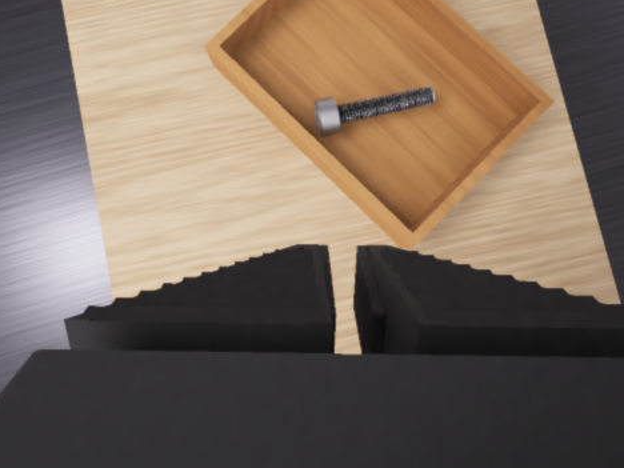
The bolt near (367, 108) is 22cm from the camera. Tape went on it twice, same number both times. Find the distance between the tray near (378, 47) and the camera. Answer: 23.4cm.
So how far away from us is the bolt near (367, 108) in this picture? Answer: 22cm.
